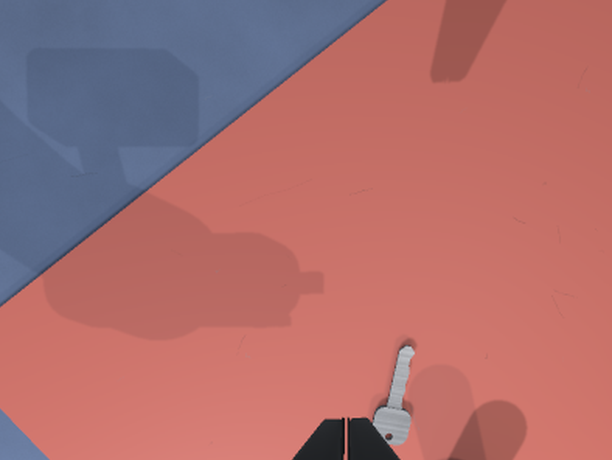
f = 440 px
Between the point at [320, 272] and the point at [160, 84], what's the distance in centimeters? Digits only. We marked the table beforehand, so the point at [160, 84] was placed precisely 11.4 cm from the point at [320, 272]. 11.4
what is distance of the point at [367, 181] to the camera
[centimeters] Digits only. 21.3
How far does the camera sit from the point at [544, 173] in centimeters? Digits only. 20.7
